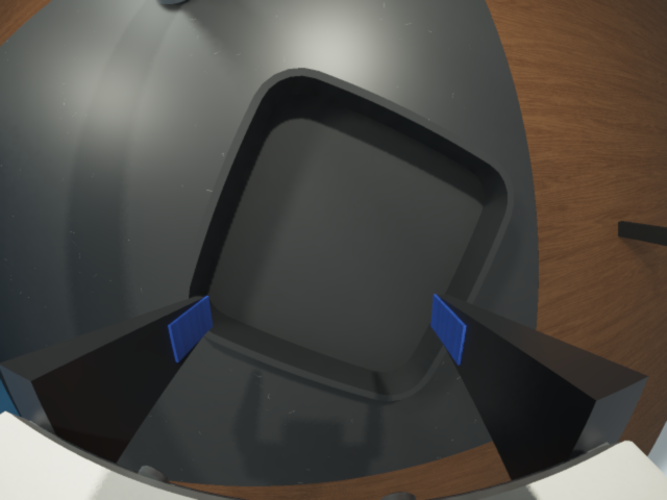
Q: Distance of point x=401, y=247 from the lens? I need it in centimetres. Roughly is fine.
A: 29 centimetres
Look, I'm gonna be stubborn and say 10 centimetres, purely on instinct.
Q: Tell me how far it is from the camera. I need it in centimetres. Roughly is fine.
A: 29 centimetres
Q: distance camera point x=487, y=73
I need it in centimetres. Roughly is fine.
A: 26 centimetres
